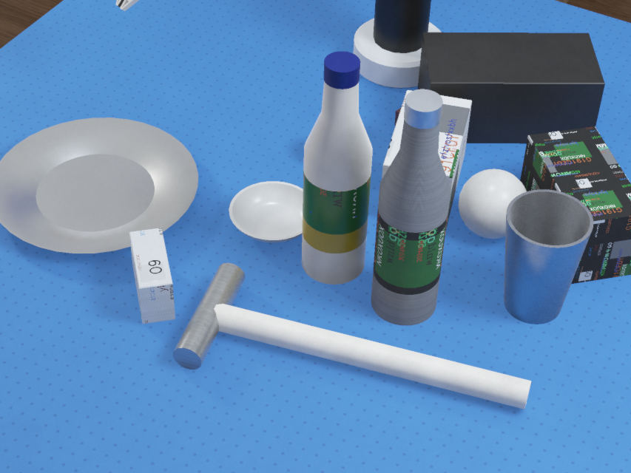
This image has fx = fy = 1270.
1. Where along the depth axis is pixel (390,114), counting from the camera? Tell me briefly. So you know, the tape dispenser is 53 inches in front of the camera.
Pixel (390,114) is at a depth of 54 inches.
